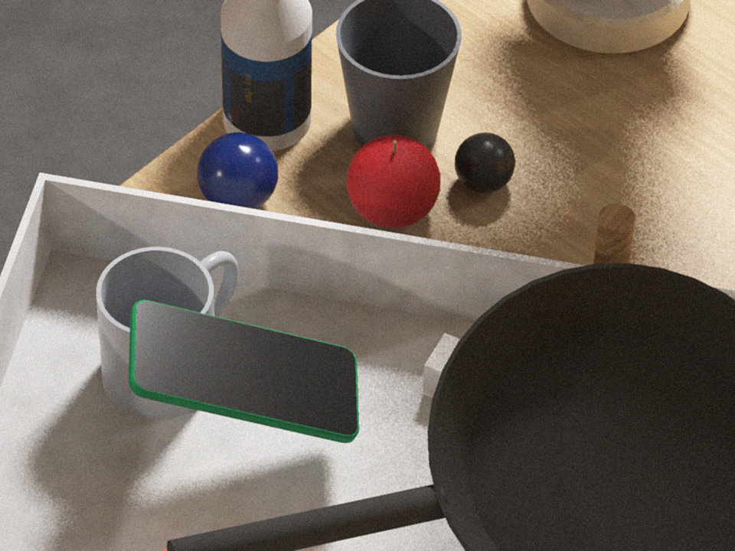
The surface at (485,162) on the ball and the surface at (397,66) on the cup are 0.11 m apart.
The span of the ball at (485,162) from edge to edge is 0.04 m.
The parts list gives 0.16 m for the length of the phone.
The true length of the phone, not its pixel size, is 0.16 m.
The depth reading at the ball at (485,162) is 2.27 m.
